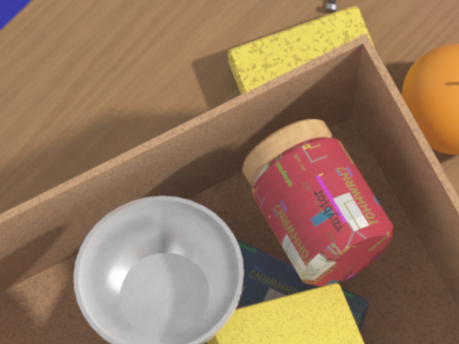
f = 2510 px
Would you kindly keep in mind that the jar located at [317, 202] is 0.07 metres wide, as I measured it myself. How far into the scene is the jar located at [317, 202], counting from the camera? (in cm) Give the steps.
Physical span = 7.0 cm (given)
Edges: (272, 229), (361, 175)
Span in pixels = sqrt((361 - 272)^2 + (229 - 175)^2) = 104 px
Distance from the camera = focal length * physical span / span in pixels = 2510 * 7.0 / 104 = 168.9 cm
